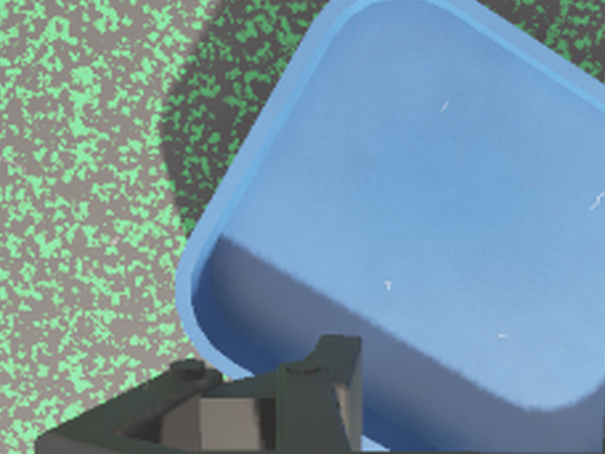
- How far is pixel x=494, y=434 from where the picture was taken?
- 21.8 cm.
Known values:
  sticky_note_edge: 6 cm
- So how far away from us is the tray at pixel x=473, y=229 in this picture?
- That's 20.9 cm.
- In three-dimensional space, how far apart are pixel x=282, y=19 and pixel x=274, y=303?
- roughly 7.1 cm
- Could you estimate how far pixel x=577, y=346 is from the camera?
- Maybe 21 cm.
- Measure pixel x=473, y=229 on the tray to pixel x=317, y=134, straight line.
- Straight line: 4.6 cm.
